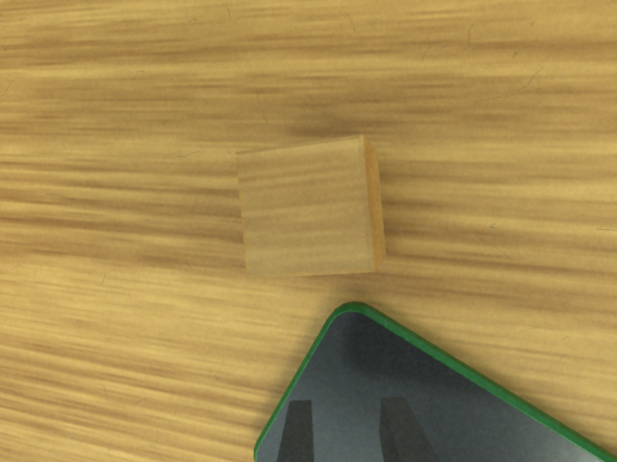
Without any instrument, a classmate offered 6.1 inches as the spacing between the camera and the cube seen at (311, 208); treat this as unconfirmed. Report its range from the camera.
4.5 inches.

